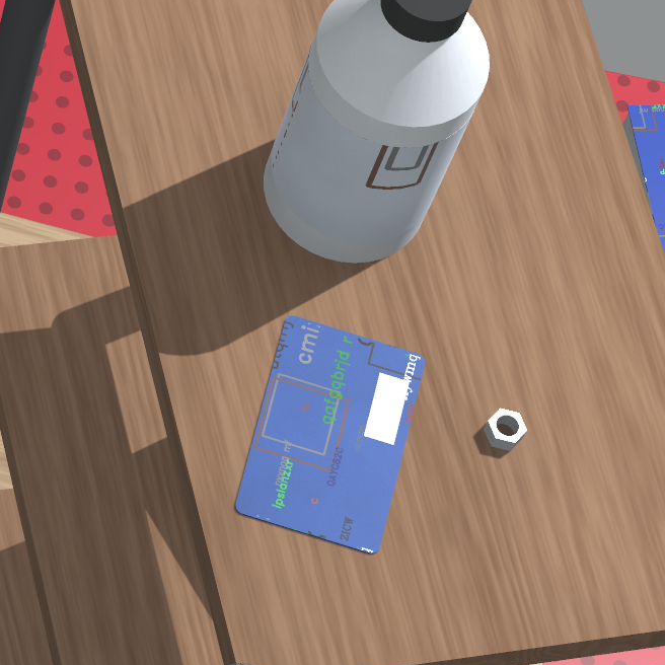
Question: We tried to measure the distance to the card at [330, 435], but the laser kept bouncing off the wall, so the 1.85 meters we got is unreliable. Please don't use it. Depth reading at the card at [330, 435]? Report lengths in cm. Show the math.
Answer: True span: about 5.4 cm
Edge pixels: (260, 415), (403, 454)
Span in the image = sqrt((403 - 260)^2 + (454 - 415)^2) = 148 px
Focal length: about 3550 px
Depth = focal length * true span / span in the image = 3550 * 5.4 / 148 = 129.5 cm
